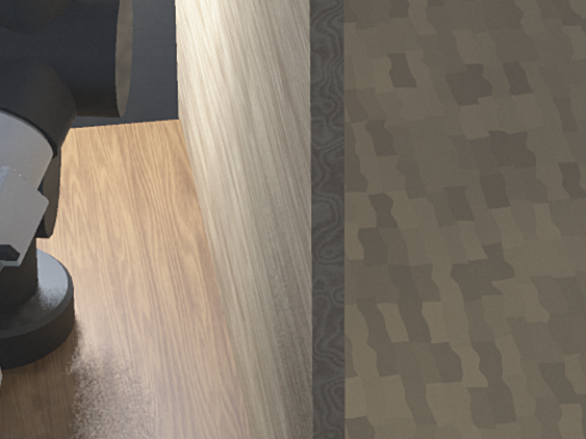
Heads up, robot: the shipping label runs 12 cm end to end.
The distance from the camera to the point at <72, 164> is 332 cm.
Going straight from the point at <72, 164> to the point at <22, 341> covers 27 cm.
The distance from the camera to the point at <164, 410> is 306 cm.
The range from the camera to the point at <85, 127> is 337 cm.
